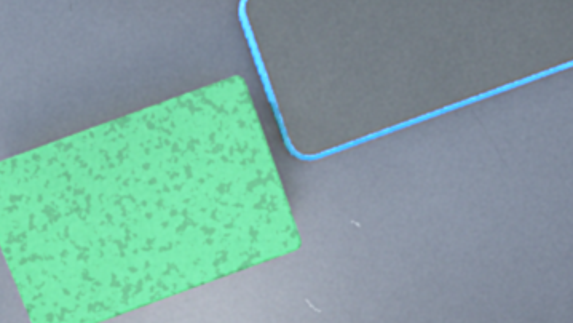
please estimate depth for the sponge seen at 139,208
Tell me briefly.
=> The sponge seen at 139,208 sits about 20.4 cm away.
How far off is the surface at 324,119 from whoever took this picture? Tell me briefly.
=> About 24.4 cm.
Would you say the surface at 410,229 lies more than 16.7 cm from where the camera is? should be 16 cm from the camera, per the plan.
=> yep
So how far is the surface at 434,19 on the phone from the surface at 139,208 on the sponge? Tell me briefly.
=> ~14.7 cm
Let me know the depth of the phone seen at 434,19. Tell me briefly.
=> Approximately 24.9 cm.
